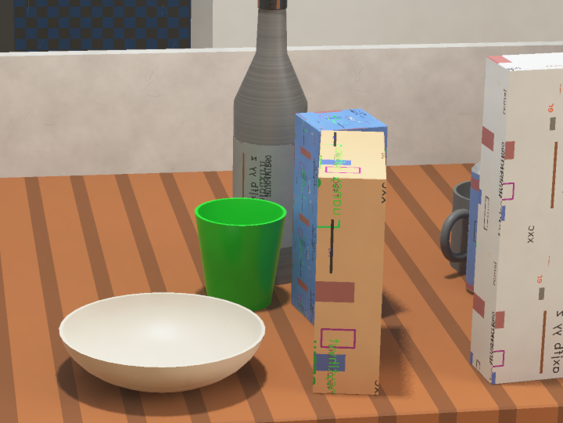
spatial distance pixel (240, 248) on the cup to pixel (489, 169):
1 foot
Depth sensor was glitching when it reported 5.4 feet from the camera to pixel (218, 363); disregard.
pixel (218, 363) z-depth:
5.5 feet
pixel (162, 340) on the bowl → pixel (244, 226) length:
0.5 feet
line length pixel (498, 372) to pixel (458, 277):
0.9 feet
